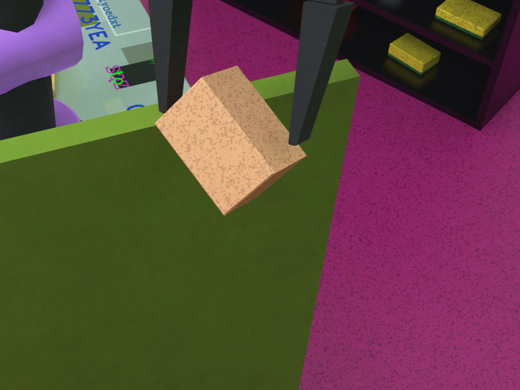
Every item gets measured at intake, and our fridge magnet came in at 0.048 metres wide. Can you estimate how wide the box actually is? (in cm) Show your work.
Depth ≈ 56.4 cm
Edges: (188, 168), (268, 106)
Apparent size = sqrt((268 - 188)^2 + (168 - 106)^2) = 101 px
Focal length ≈ 1000 px
Real size = depth * apparent size / focal length = 56.4 * 101 / 1000 = 5.7 cm
